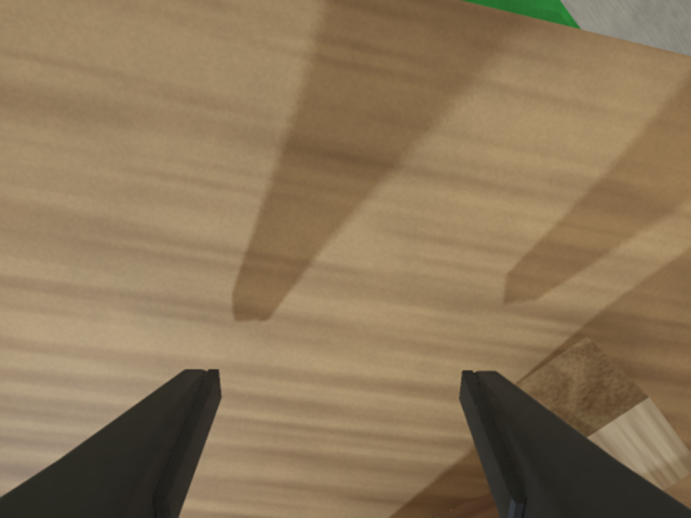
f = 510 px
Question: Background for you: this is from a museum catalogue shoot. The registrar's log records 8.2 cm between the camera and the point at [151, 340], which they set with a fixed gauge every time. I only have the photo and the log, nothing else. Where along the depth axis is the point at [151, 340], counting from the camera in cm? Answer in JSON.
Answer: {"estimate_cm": 8.2}

